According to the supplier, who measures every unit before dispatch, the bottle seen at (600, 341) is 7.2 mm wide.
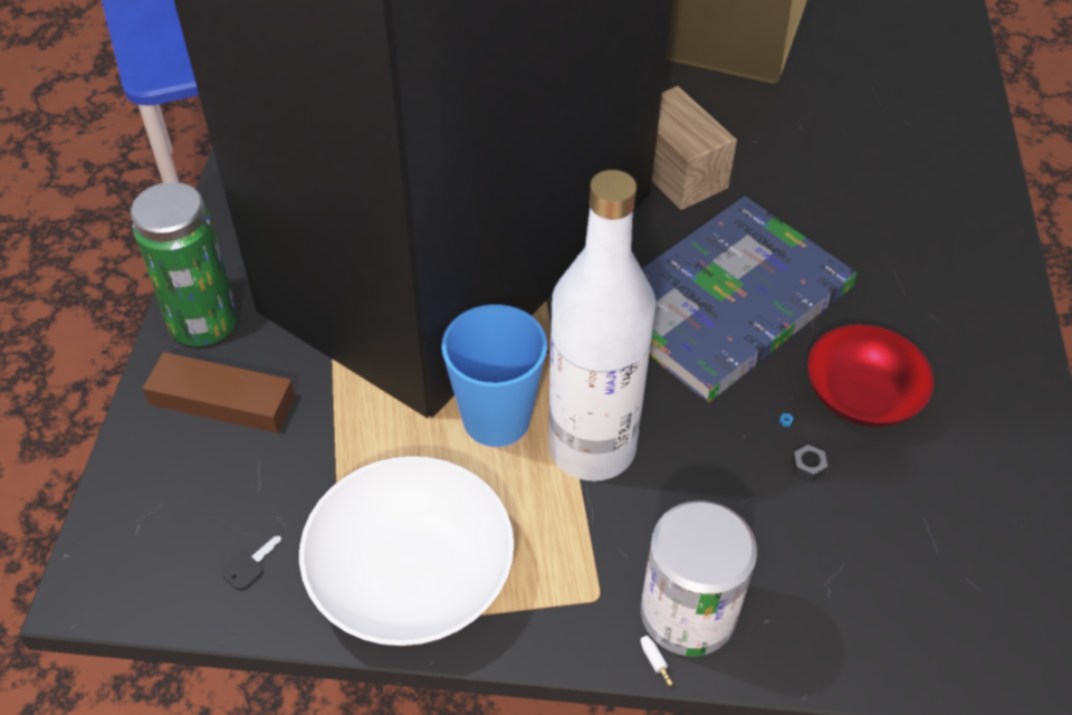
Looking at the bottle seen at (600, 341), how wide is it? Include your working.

7.2 mm can't be right, so I'll go by the picture.
Distance from the camera ~ 87.3 cm
Edges: (552, 322), (651, 328)
Span in the image = sqrt((651 - 552)**2 + (328 - 322)**2) = 99 px
Focal length ~ 1200 px
True span = distance from the camera * span in the image / focal length = 87.3 * 99 / 1200 = 7.2 cm
